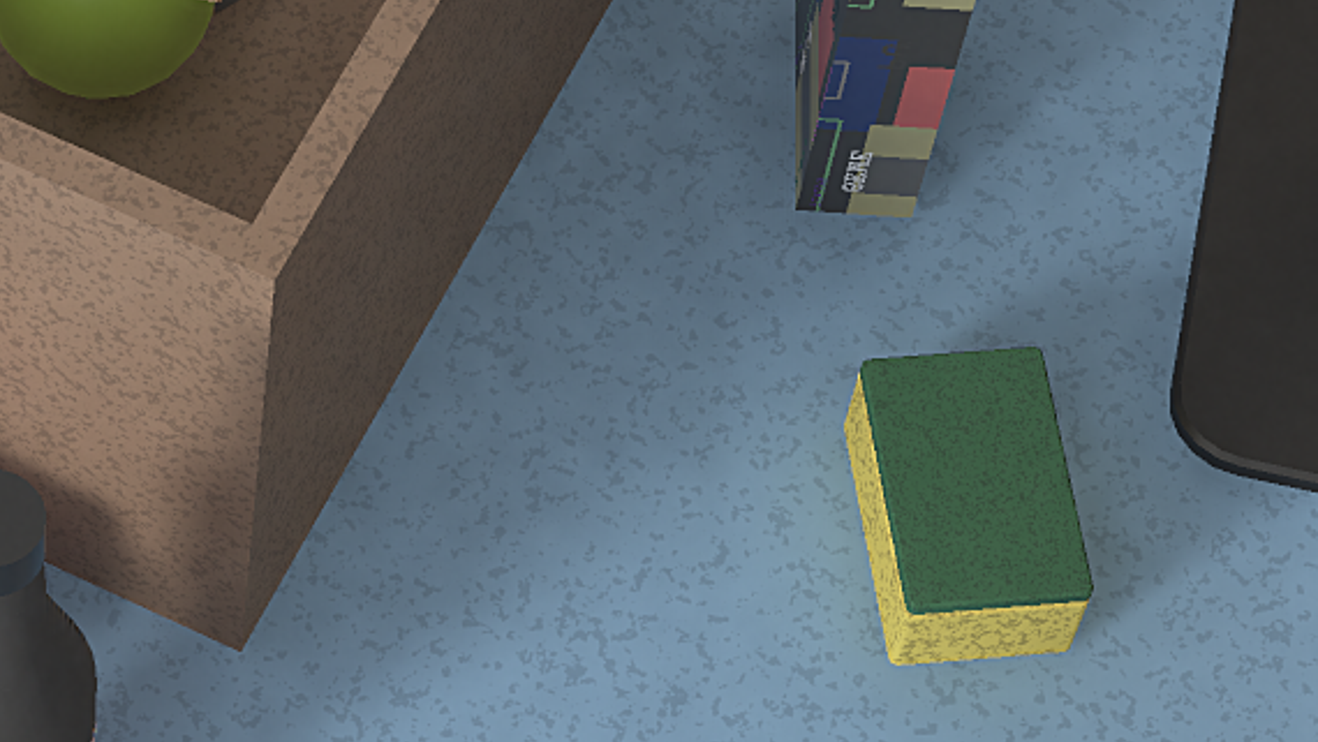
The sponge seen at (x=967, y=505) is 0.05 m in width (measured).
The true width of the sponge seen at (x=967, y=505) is 0.05 m.
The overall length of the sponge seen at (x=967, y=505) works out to 0.07 m.
